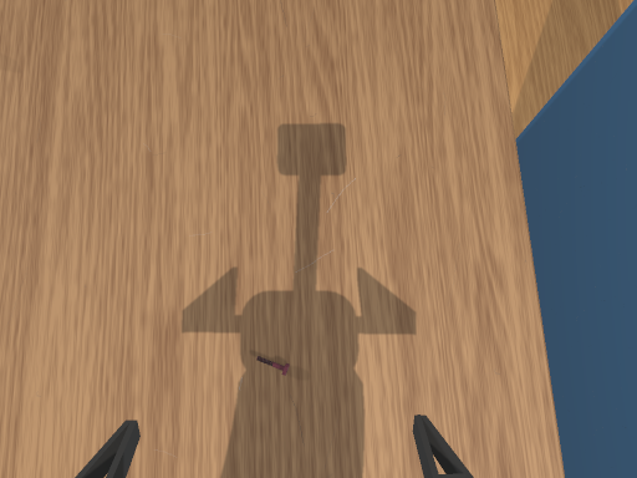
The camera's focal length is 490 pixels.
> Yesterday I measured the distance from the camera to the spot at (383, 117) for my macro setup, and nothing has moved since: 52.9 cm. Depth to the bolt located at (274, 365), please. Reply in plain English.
Measured from the camera, the bolt located at (274, 365) is 47.1 cm away.
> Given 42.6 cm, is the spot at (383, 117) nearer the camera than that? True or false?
false
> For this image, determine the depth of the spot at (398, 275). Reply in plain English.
Seen from the camera, the spot at (398, 275) lies at a depth of 49.2 cm.
